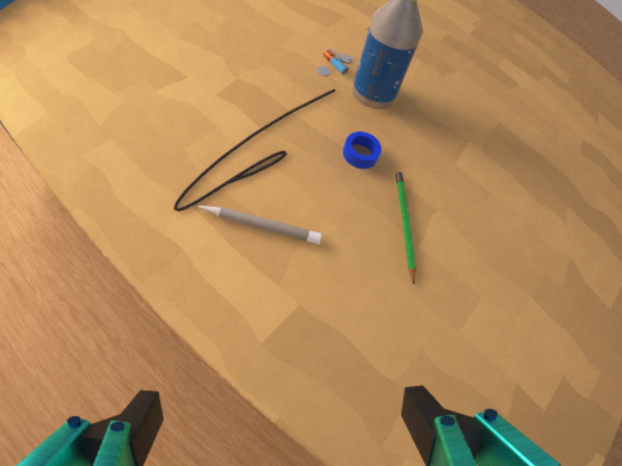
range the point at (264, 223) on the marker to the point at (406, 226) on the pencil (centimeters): 16.8
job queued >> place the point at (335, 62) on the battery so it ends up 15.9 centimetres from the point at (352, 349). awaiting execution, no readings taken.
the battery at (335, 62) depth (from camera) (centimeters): 55.5
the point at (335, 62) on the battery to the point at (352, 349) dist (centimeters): 42.2
